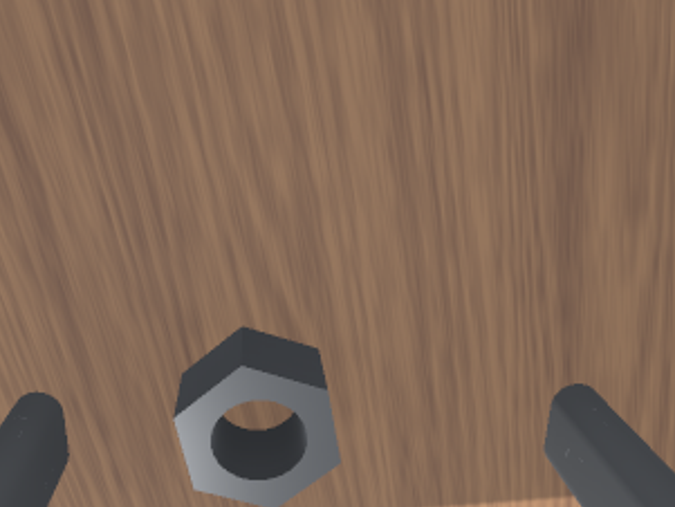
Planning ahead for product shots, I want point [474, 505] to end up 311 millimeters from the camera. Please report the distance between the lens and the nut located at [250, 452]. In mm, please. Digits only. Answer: 136
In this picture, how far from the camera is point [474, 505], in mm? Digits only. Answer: 161
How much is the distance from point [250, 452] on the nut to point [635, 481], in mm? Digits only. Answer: 76
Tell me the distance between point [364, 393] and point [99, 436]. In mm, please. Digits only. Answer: 64
